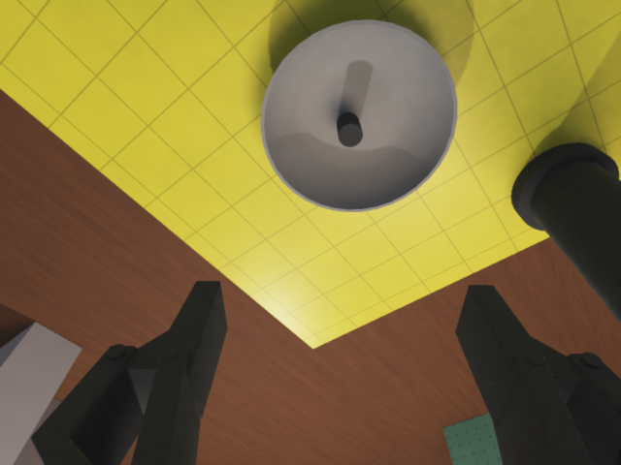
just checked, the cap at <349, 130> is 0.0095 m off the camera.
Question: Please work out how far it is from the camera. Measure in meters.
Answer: About 0.309 m, going by the photo. Is 0.0095 m a typo?

